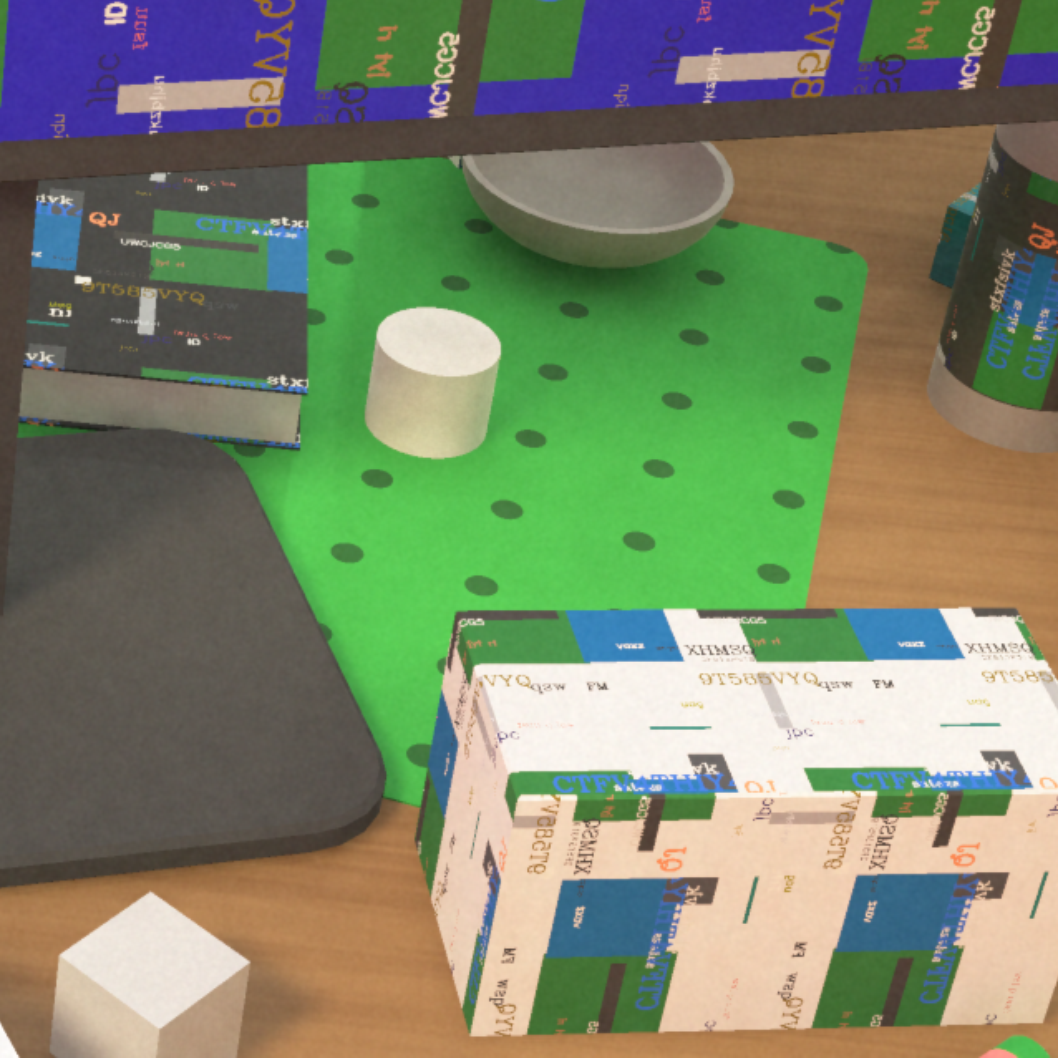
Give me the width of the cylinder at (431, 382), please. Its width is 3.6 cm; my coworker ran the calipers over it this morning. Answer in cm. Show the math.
Actual span = 3.6 cm (from the question)
There's nothing to calculate: the width is 3.6 cm.
